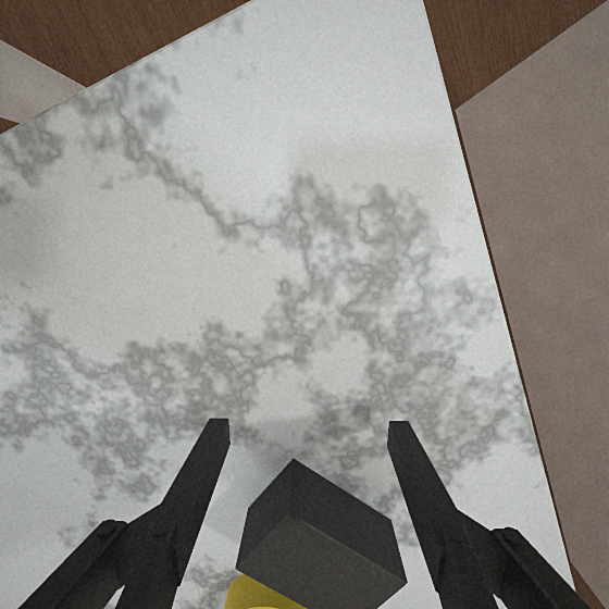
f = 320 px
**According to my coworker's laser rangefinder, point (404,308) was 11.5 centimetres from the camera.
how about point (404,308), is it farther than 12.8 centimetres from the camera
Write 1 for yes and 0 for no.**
0

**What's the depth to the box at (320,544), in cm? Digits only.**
11.2

